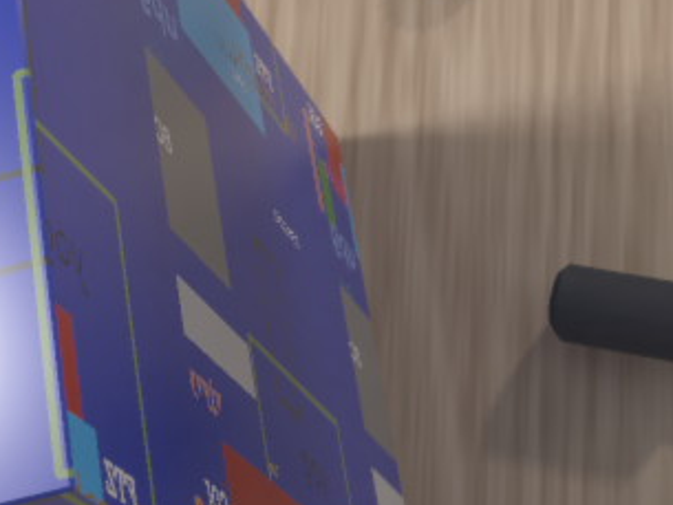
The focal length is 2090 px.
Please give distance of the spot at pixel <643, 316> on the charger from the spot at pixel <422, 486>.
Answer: 8.9 cm.
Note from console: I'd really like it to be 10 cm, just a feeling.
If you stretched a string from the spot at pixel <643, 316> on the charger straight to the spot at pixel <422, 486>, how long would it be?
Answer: 8.9 cm.
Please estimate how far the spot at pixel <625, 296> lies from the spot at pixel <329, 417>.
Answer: 10.5 cm.
